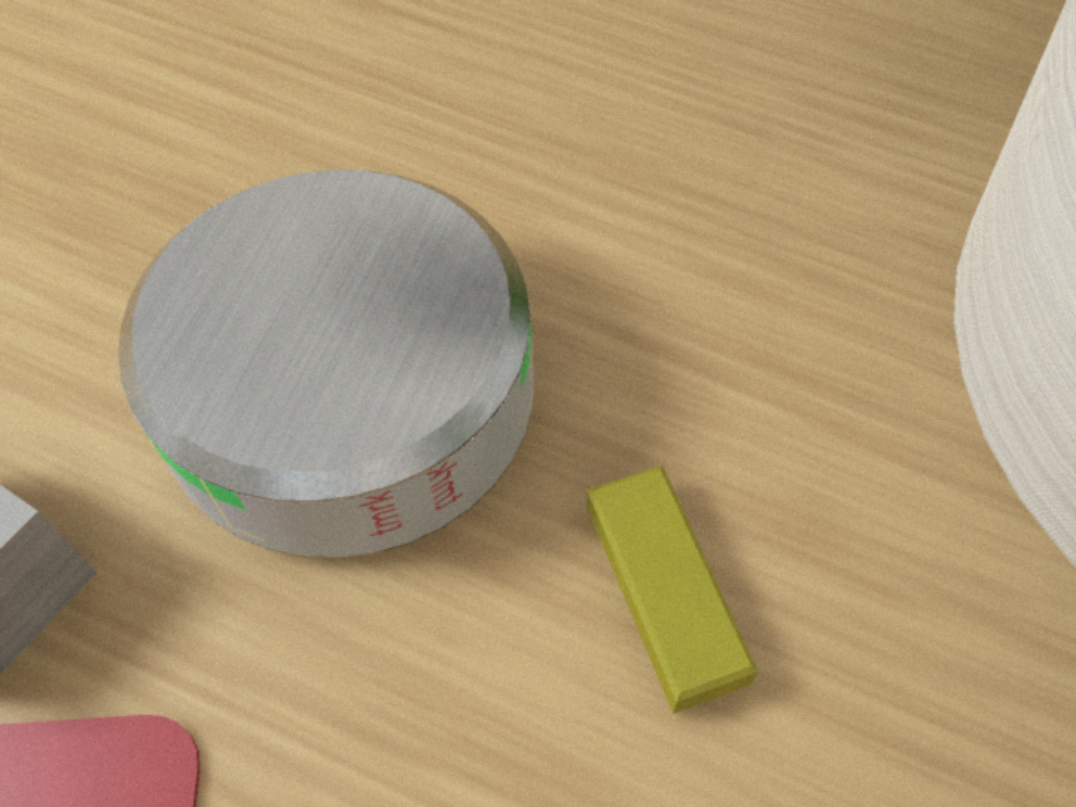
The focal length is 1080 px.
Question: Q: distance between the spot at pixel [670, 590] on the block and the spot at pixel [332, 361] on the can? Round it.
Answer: 3 inches.

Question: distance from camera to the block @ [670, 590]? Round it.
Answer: 9 inches.

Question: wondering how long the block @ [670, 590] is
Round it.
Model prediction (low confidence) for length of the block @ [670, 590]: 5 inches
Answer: 2 inches.

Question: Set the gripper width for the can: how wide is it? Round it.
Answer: 3 inches.

